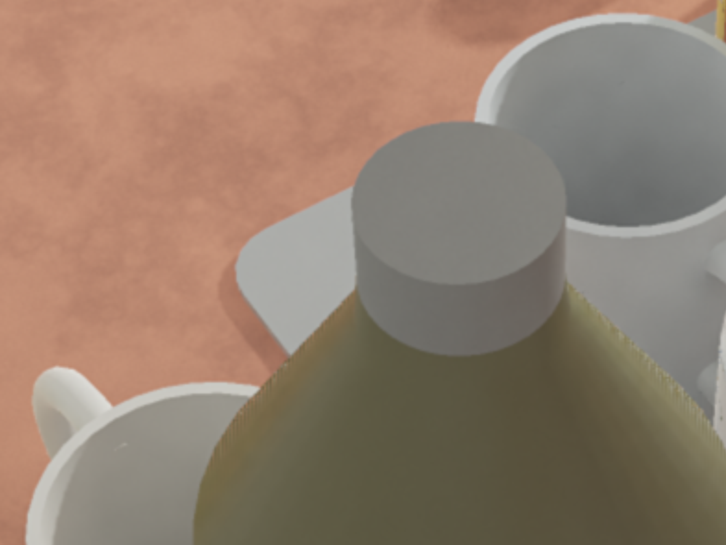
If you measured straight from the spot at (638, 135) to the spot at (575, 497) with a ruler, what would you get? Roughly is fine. I'd say 35 cm.
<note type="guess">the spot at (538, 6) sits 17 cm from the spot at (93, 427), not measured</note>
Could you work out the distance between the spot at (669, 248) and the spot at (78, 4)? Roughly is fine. Somewhere around 24 cm.
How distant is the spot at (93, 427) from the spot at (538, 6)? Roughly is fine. My estimate is 24 cm.
